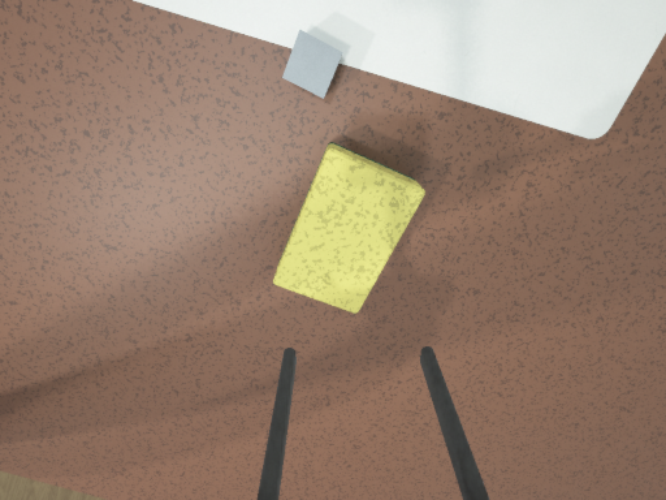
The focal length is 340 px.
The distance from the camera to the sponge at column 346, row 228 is 0.243m.
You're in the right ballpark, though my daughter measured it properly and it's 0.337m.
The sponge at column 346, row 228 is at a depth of 0.337m.
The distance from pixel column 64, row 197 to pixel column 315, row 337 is 0.326m.
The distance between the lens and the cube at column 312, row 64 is 0.277m.
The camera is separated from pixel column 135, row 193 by 0.365m.
